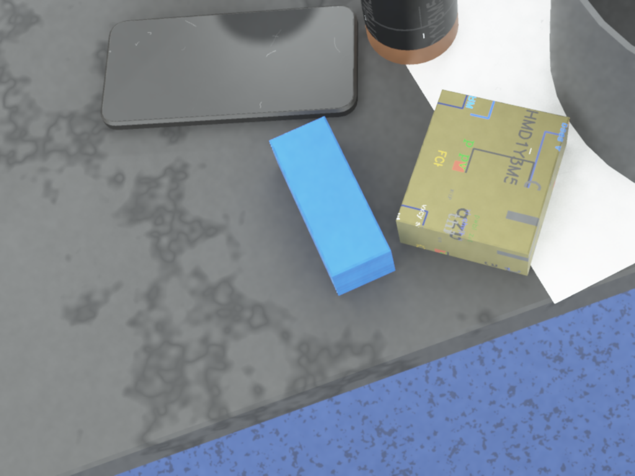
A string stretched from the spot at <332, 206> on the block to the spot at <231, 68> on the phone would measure 12 cm.
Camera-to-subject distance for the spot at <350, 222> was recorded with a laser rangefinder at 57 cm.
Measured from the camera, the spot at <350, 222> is 57 cm away.
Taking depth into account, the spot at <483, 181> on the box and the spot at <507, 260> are 4.2 cm apart.
